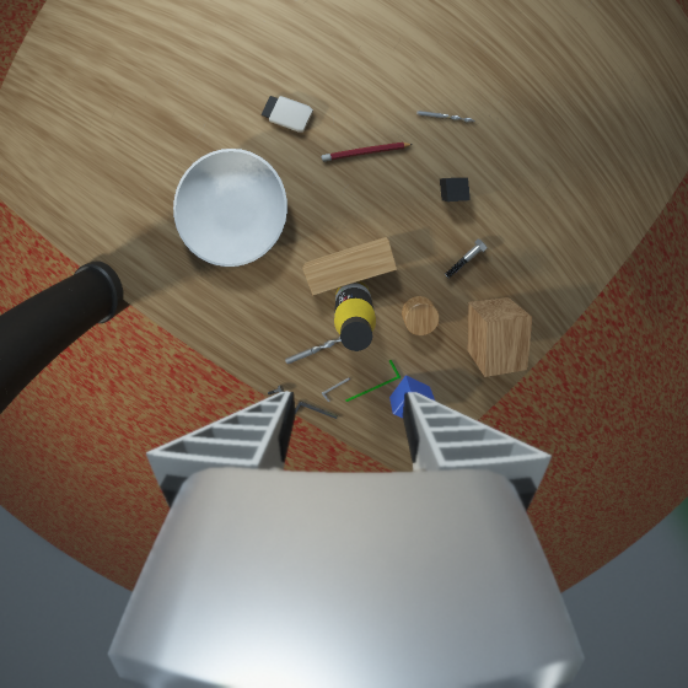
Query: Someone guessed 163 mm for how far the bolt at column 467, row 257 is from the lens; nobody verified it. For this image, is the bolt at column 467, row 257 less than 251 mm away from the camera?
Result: No
